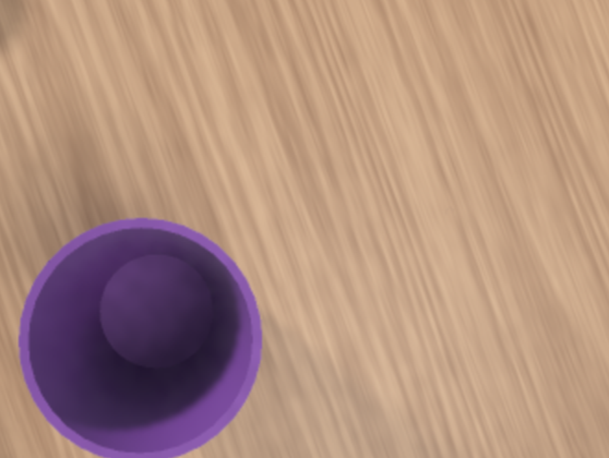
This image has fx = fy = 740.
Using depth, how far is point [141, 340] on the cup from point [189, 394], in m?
Around 0.046 m
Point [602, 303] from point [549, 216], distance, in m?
Around 0.043 m
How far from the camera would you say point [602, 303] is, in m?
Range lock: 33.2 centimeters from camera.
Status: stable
0.332 m
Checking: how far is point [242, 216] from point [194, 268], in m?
Around 0.03 m
